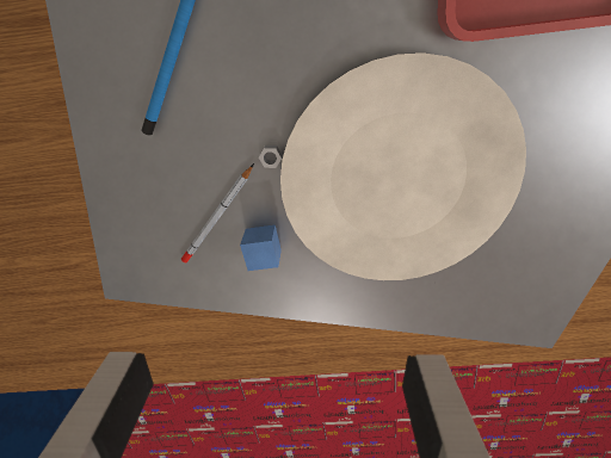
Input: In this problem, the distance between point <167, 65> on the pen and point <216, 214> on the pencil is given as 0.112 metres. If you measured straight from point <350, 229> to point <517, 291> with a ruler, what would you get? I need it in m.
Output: 0.168 metres
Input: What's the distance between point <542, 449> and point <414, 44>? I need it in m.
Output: It comes to 1.781 metres.
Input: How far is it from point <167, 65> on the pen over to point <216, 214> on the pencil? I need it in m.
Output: 0.112 metres
